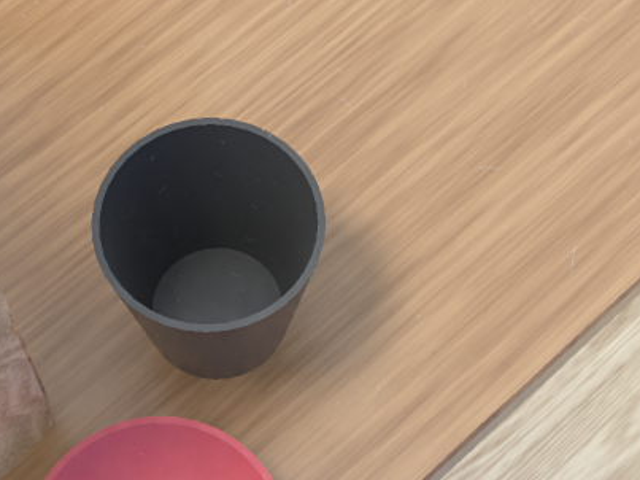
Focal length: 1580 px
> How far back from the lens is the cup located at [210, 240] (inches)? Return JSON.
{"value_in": 27.7}
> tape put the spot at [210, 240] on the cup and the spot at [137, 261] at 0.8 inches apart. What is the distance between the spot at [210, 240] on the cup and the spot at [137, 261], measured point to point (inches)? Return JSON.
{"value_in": 0.8}
